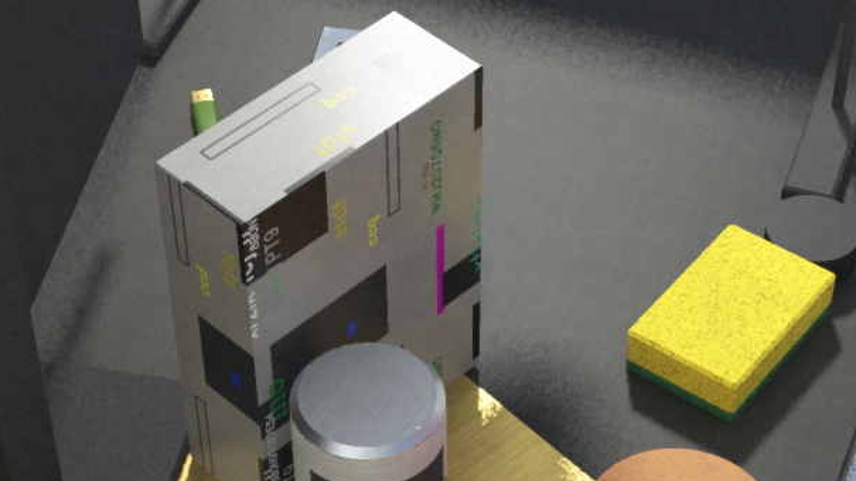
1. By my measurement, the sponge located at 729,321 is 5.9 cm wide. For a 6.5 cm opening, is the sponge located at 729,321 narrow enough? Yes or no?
Yes.
